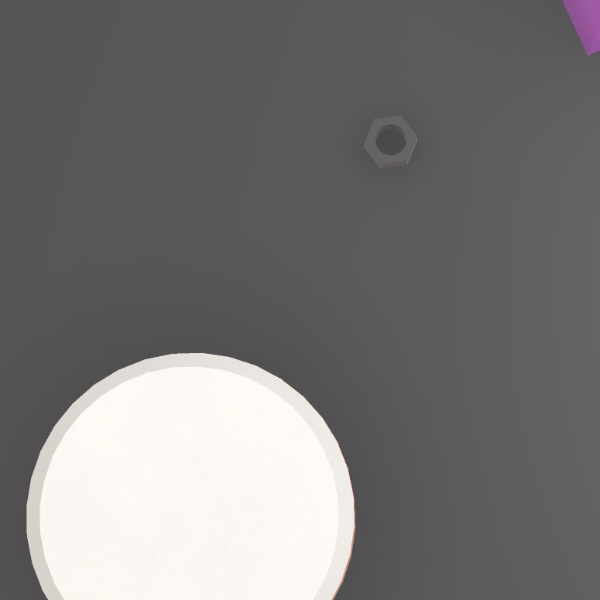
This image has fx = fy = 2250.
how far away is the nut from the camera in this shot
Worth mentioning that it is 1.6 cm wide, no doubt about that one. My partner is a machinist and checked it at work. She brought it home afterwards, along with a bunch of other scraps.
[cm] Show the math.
Real size = 1.6 cm (as stated)
Edges: (365, 145), (417, 138)
Apparent size = sqrt((417 - 365)**2 + (145 - 138)**2) = 52 px
Depth = focal length * real size / apparent size = 2250 * 1.6 / 52 = 69.2 cm
